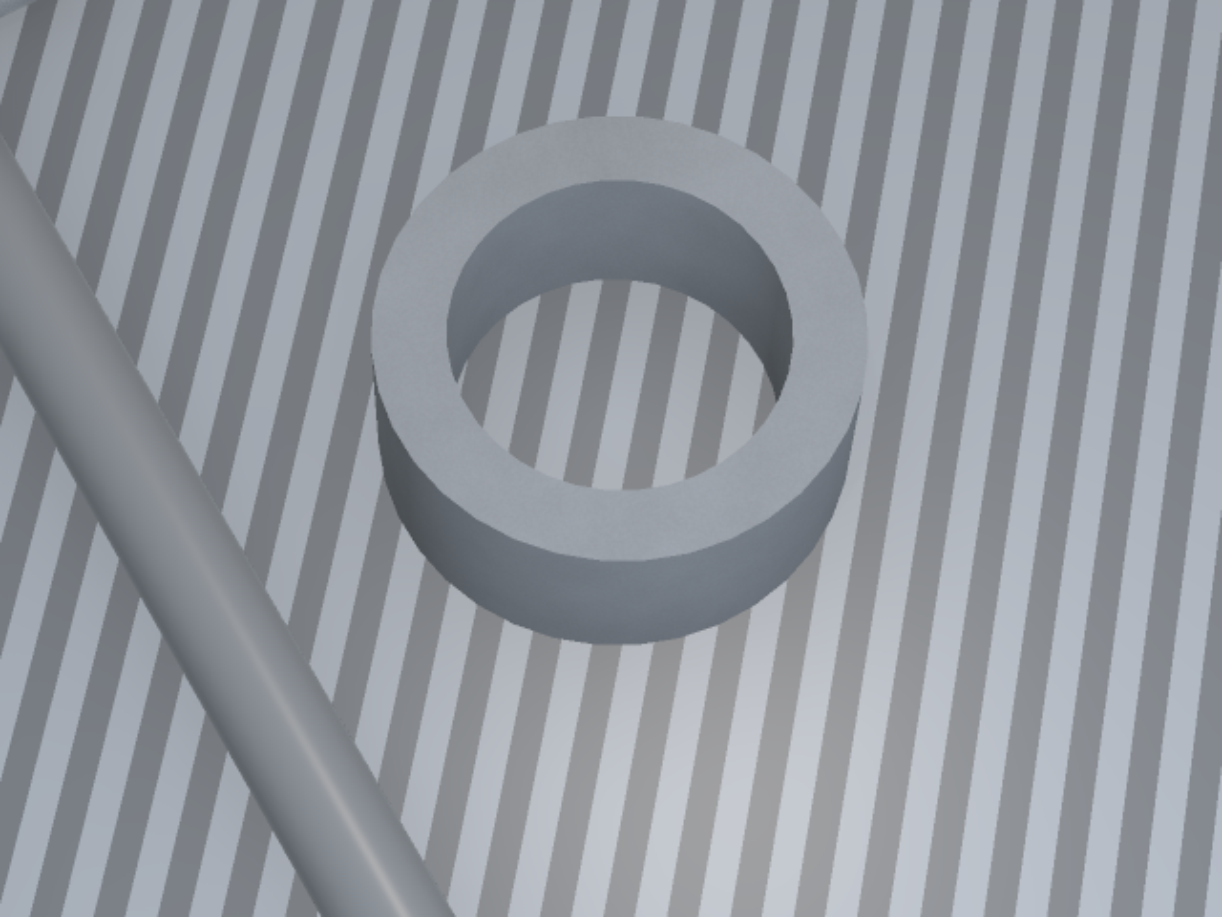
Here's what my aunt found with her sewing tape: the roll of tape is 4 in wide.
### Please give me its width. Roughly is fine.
4 in wide.

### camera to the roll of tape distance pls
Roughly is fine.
The camera is 33 in from the roll of tape.

